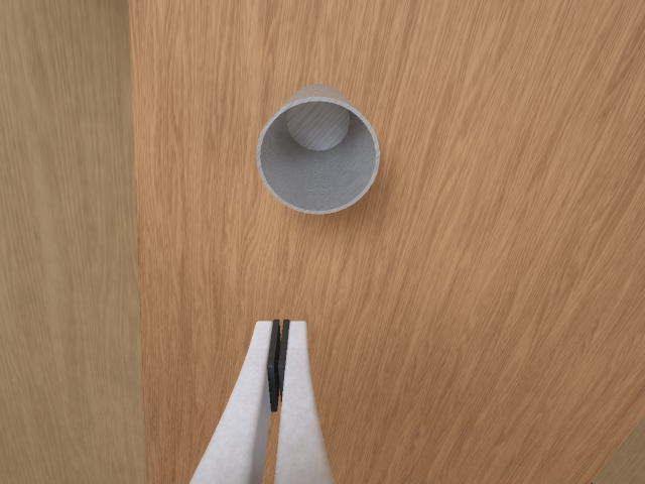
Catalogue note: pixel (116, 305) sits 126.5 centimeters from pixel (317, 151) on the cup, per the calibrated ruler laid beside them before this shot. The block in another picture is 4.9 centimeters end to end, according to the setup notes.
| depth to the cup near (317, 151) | 44.4 centimeters |
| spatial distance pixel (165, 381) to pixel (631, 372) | 61.1 centimeters |
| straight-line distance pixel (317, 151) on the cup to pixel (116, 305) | 126.5 centimeters |
